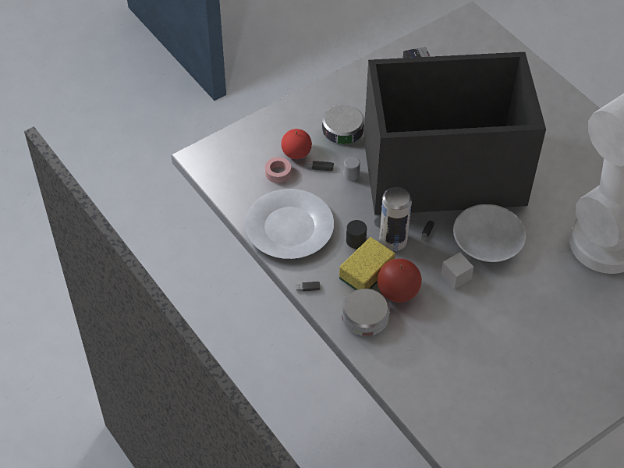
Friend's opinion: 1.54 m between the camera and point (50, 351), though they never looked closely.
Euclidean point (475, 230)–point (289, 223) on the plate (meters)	0.36
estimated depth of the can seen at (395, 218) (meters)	2.14
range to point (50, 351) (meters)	3.08
